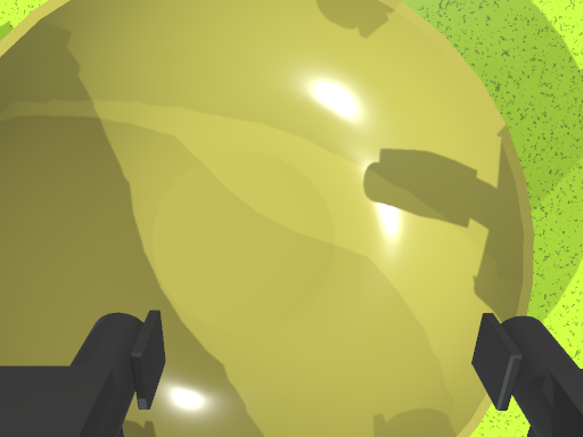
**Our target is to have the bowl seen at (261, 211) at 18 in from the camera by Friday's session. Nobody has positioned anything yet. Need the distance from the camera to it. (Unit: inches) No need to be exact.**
Roughly 7 in from the viewpoint.

